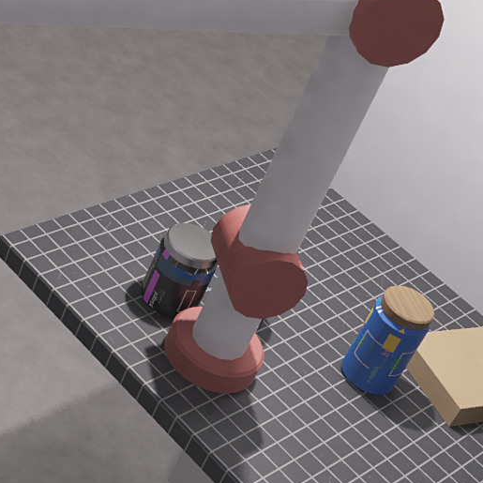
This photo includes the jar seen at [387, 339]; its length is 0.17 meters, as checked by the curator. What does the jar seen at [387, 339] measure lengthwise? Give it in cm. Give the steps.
Physical size ≈ 17.0 cm (given)
So the length is 17.0 cm.
